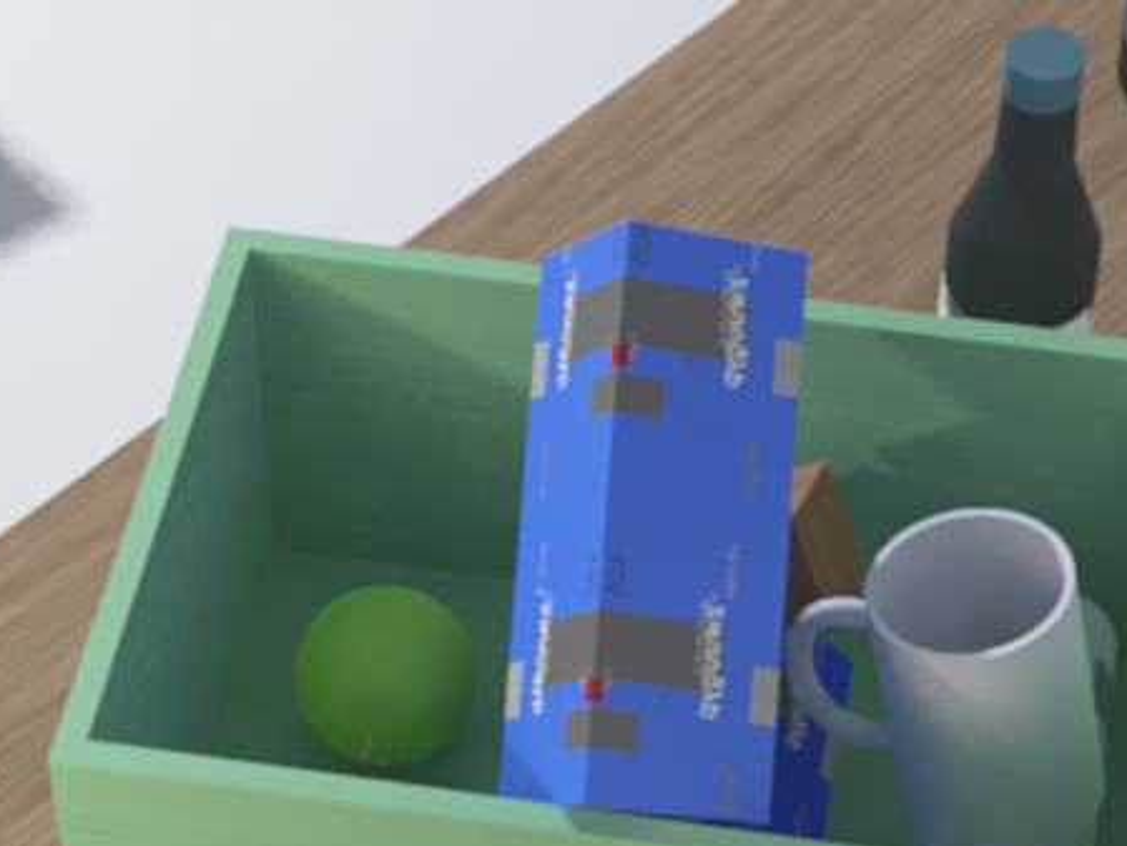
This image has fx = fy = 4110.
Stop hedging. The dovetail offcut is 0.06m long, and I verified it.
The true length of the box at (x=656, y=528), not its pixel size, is 0.2m.
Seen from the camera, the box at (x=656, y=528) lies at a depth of 1.36m.
